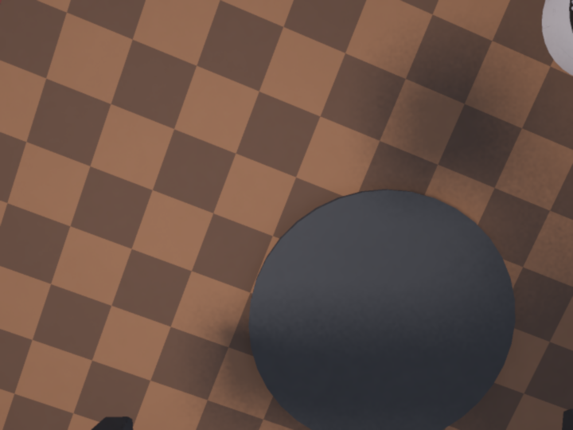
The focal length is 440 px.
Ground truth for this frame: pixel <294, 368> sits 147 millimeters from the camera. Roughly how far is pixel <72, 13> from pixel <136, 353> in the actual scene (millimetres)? 109 millimeters.
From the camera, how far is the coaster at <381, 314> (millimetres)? 145 millimeters.
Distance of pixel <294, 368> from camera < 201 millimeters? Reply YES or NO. YES.
